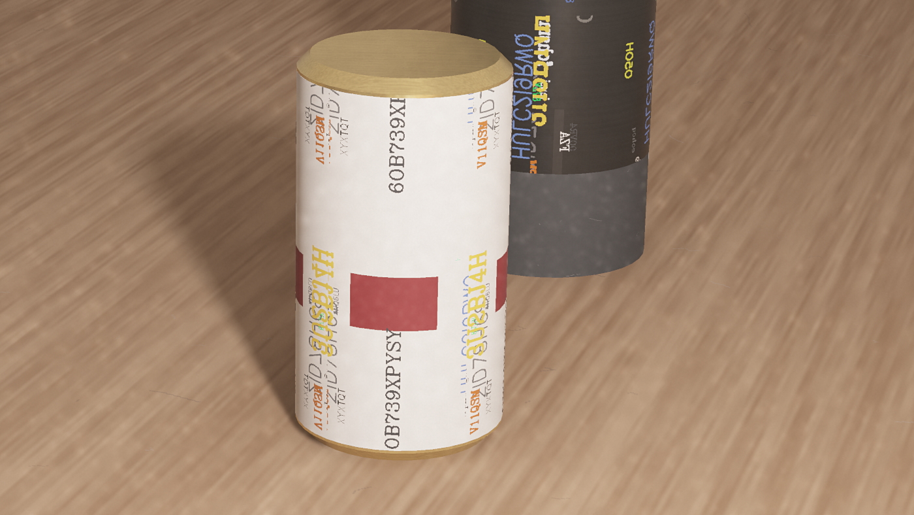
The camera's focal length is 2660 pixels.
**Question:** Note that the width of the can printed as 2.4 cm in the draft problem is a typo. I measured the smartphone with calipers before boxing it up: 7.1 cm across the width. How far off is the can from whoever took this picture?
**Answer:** The camera is separated from the can by 79.4 cm.

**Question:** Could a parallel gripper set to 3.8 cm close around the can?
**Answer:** No

